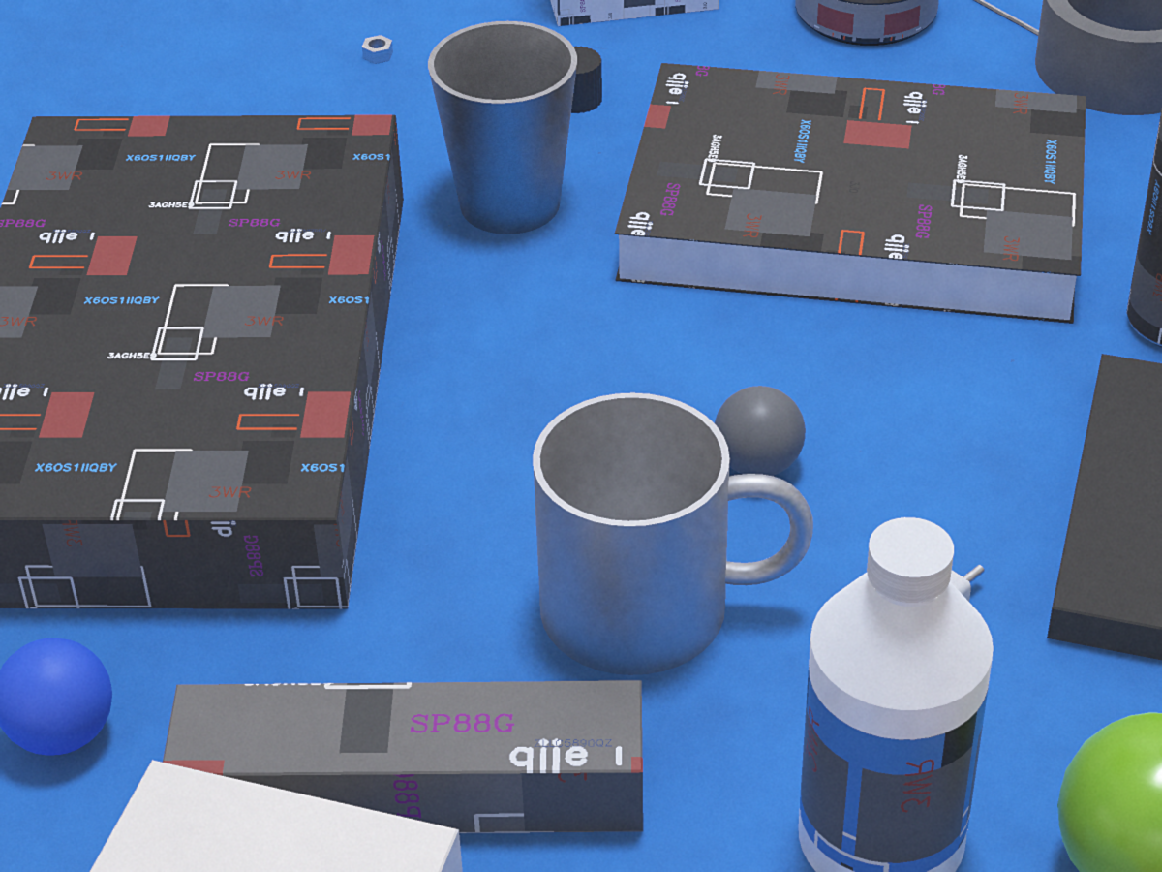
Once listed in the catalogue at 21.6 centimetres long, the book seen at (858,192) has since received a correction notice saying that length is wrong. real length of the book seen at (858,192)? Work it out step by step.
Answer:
Depth ≈ 120.4 cm
Edges: (632, 168), (1082, 210)
Size in pixels = √((1082 - 632)² + (210 - 168)²) = 452 px
Focal length ≈ 2320 px
Real size = depth · size in pixels / focal length = 120.4 · 452 / 2320 = 23.5 cm
